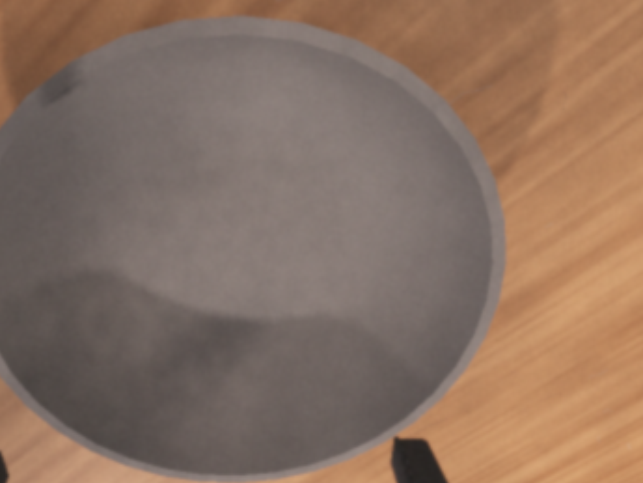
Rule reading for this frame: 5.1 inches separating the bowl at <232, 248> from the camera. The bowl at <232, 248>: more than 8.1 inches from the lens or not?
no

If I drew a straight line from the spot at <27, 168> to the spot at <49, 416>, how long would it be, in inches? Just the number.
2.2

